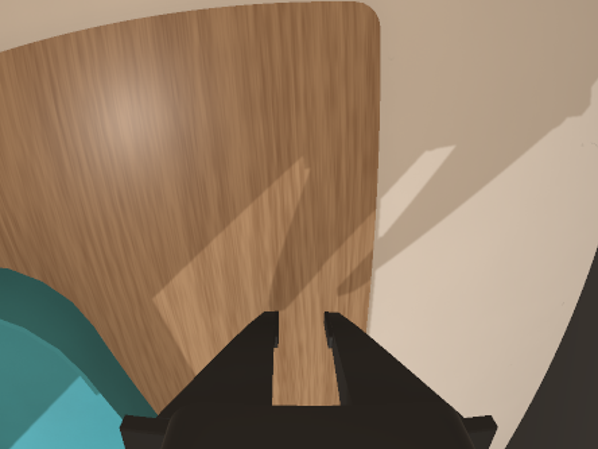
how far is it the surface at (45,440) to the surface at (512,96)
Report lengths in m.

0.27 m

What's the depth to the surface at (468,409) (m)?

0.26 m

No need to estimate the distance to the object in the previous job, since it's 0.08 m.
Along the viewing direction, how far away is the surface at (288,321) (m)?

0.17 m

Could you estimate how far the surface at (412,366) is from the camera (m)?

0.22 m

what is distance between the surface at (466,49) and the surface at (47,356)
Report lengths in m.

0.2 m

